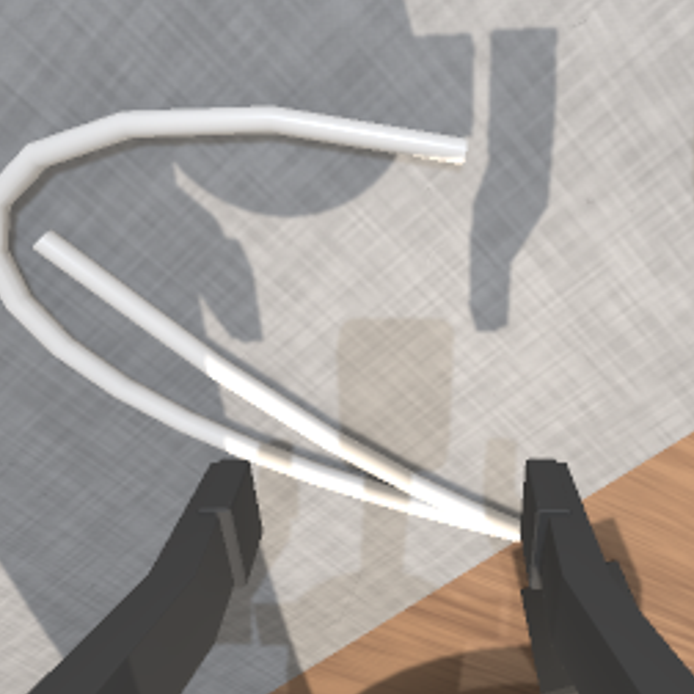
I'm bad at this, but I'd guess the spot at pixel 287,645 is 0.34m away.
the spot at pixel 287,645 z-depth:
0.25m
